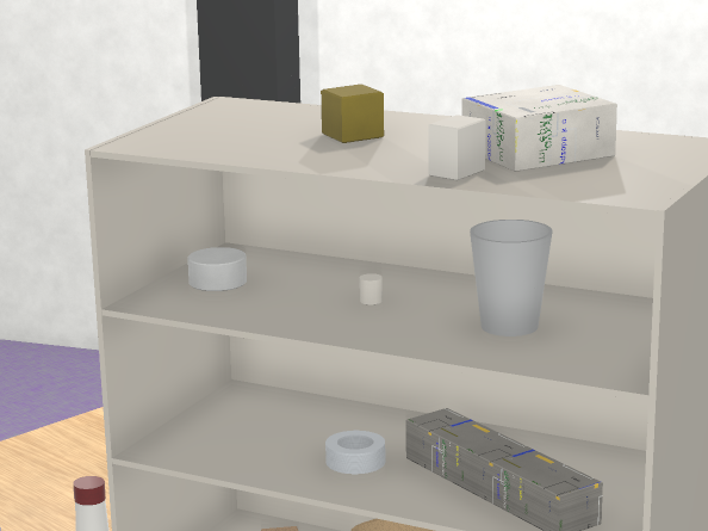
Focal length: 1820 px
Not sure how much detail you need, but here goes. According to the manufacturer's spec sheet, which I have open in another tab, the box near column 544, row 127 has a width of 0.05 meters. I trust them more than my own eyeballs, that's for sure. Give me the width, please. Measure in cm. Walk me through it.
Real span ~ 5.0 cm, as given
No estimate is needed, so the answer is 5.0 cm.
